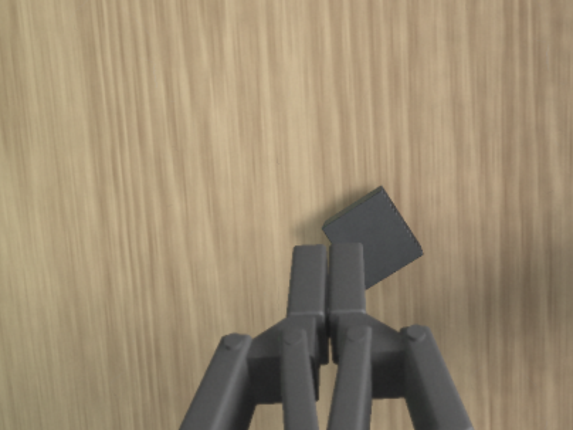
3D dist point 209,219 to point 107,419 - 20.5 centimetres
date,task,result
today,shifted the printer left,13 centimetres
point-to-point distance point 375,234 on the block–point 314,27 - 16.9 centimetres
